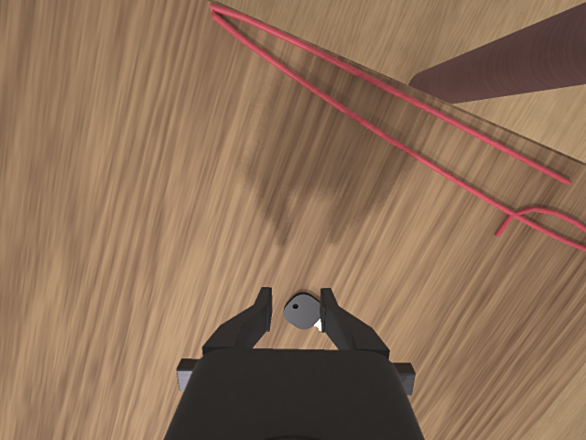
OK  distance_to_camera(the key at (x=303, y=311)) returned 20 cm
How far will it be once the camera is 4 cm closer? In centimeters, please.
16
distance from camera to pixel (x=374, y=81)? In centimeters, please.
15.9
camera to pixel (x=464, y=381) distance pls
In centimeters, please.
22.6
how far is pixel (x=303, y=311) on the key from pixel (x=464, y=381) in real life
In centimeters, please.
14.1
